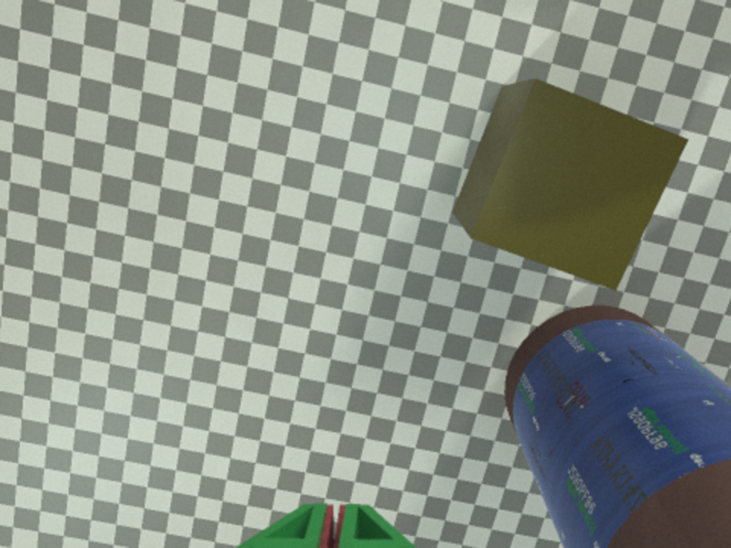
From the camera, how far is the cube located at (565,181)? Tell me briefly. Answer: About 0.15 metres from the camera.
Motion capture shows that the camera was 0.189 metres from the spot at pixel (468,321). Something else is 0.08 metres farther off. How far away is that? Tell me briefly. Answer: Going by the figure you gave, it's 0.269 metres.
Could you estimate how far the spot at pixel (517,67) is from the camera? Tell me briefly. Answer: Depth: 0.168 metres.
